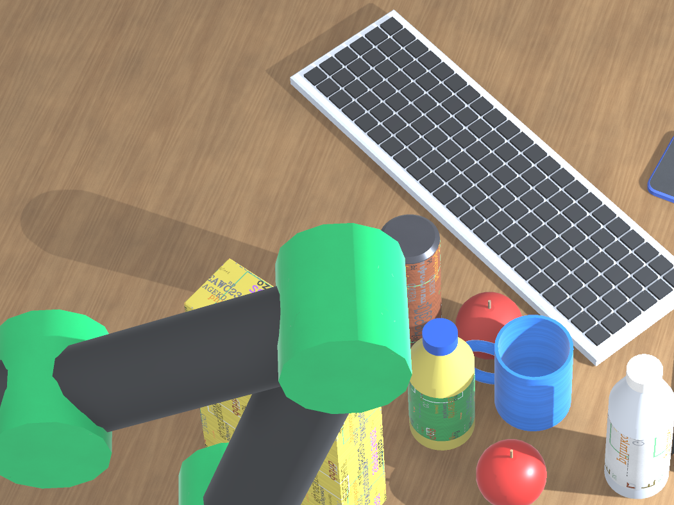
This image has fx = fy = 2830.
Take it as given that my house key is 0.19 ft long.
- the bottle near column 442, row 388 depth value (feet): 7.8
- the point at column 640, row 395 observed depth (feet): 7.6
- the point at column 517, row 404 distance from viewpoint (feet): 8
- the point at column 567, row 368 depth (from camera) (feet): 8
